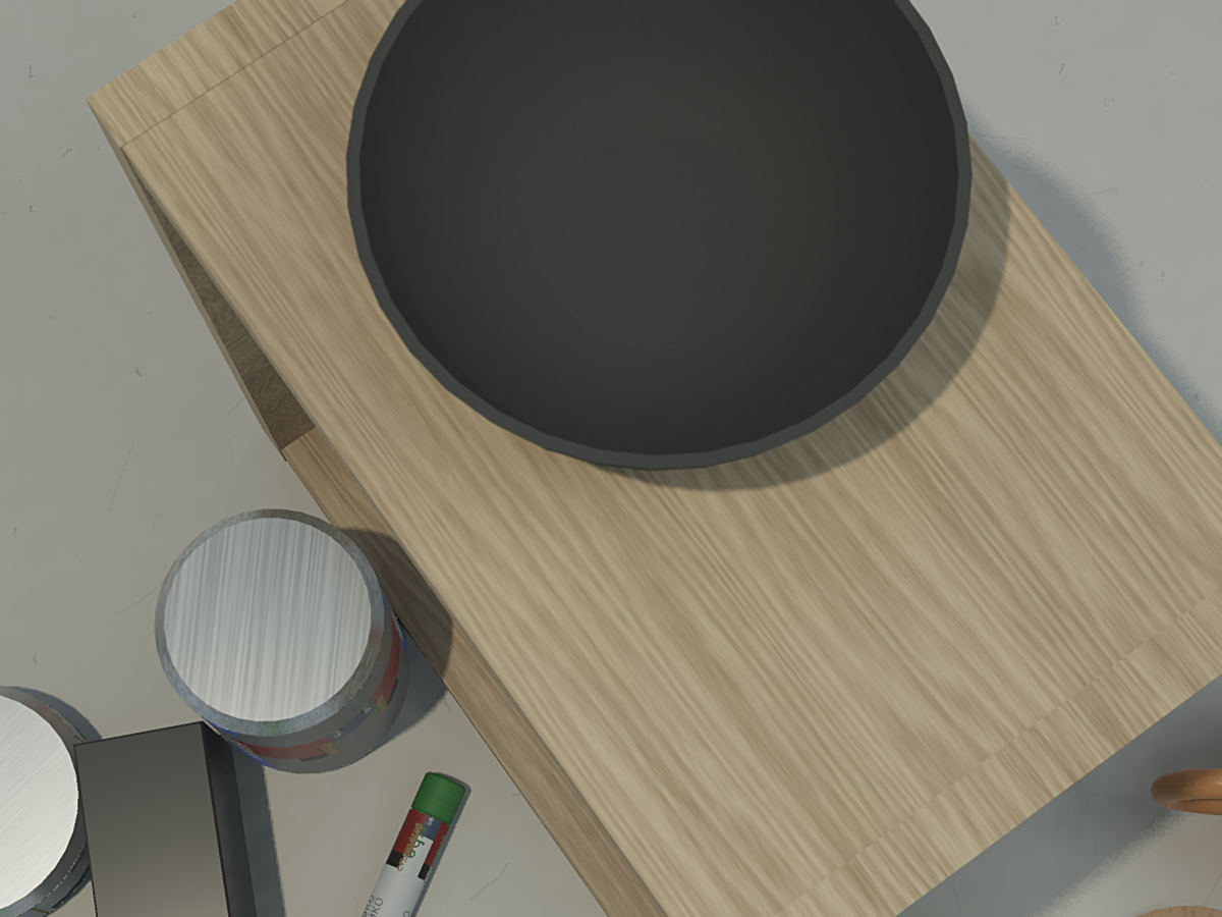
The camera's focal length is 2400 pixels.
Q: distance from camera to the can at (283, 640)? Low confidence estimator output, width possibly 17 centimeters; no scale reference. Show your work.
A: True size ≈ 7.2 cm
Opposite edges: (211, 726), (362, 553)
Size in the image = sqrt((362 - 211)^2 + (726 - 553)^2) = 230 px
Distance = focal length * true size / size in the image = 2400 * 7.2 / 230 = 75.1 cm
